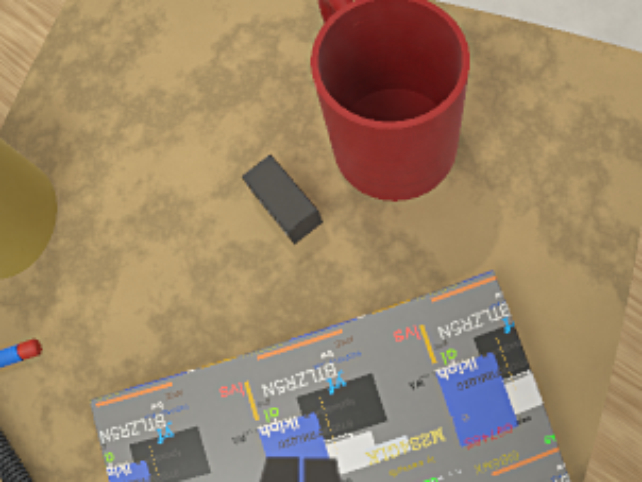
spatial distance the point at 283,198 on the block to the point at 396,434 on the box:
5 inches
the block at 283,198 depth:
13 inches
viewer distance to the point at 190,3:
15 inches
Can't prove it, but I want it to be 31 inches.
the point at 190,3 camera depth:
15 inches
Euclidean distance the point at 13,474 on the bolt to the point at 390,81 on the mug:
11 inches
